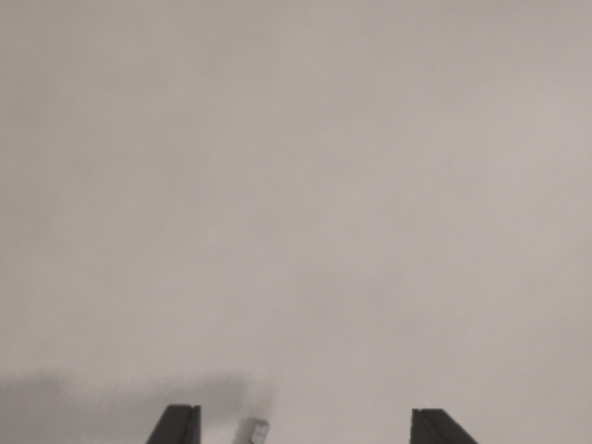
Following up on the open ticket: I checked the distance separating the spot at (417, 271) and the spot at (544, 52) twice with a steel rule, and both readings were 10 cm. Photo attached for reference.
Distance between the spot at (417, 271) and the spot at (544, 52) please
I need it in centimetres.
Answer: 10 cm.
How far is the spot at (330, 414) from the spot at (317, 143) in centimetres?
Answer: 11.5 cm.
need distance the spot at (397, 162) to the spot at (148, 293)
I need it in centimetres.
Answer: 11.3 cm.
